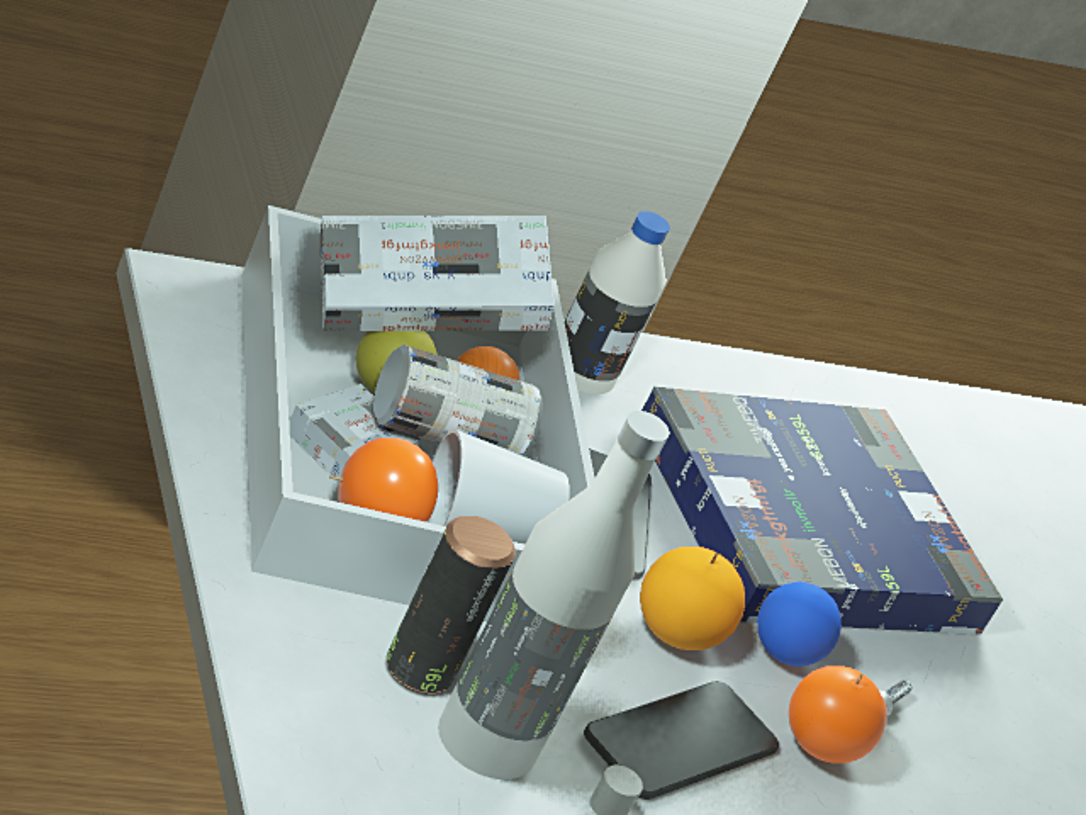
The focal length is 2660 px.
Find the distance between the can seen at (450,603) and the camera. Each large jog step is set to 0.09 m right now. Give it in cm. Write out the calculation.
True size ≈ 5.1 cm
Edge pixels: (418, 589), (482, 620)
Apparent size = √((482 - 418)² + (620 - 589)²) = 71 px
Distance from the camera = focal length · true size / apparent size = 2660 · 5.1 / 71 = 191.1 cm
